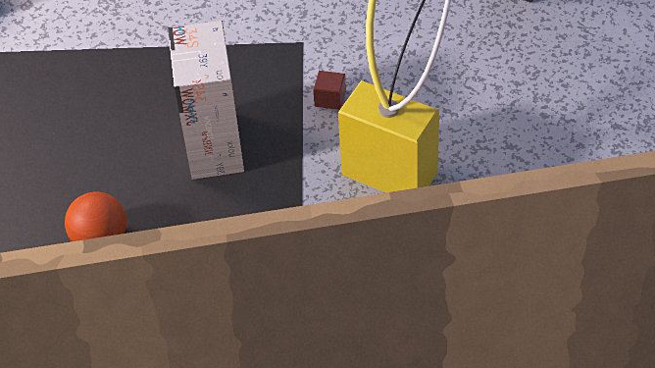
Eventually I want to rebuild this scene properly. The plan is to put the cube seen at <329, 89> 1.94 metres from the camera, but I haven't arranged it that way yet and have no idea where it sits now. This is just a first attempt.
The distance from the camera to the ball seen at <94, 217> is 1.52 metres.
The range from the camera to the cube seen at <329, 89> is 1.66 metres.
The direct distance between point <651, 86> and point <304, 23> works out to 0.45 metres.
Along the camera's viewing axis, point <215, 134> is 1.57 metres out.
